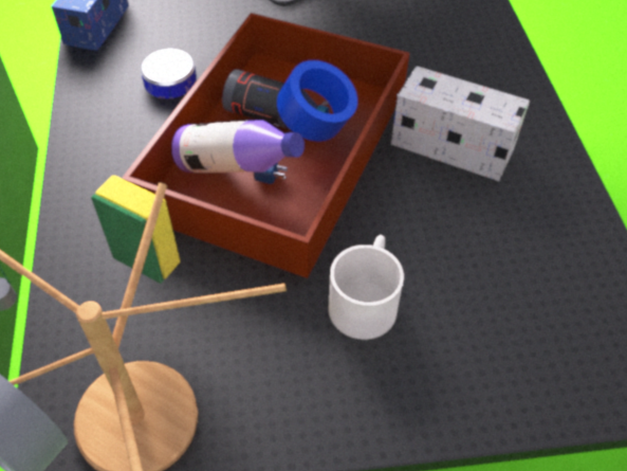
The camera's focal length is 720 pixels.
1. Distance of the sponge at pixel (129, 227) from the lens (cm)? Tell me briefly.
The sponge at pixel (129, 227) sits about 74 centimeters away.
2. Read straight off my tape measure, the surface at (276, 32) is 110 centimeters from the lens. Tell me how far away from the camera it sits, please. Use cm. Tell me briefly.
Depth: 110 centimeters.
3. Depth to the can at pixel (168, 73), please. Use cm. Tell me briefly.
It's 107 centimeters away.
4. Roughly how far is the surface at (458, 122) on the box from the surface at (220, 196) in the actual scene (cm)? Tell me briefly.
33 centimeters
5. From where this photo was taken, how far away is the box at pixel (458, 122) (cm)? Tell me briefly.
95 centimeters from the camera.
